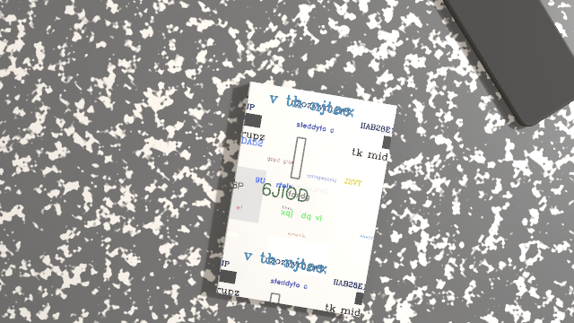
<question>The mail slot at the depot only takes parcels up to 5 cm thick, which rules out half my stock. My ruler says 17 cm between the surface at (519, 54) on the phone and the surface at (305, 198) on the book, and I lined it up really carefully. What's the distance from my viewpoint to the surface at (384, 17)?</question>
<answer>Roughly 32 cm.</answer>
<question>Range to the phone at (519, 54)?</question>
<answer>Roughly 31 cm.</answer>
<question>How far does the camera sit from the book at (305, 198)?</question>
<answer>Roughly 32 cm.</answer>
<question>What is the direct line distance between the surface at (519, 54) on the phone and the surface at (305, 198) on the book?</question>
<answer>17 cm.</answer>
